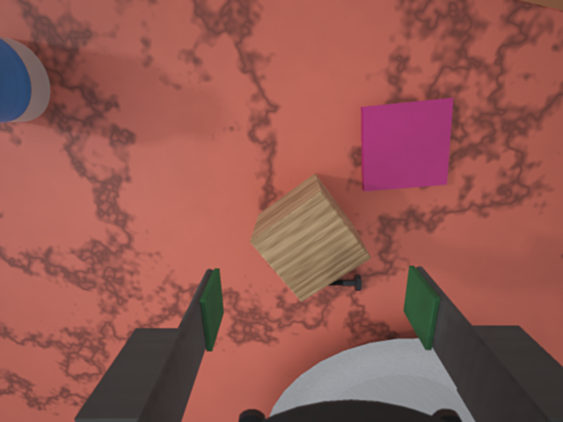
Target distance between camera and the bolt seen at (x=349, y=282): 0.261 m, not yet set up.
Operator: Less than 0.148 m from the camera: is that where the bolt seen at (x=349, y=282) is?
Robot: no
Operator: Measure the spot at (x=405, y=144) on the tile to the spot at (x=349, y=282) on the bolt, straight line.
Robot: 0.104 m
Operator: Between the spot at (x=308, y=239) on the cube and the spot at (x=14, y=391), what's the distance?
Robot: 0.323 m
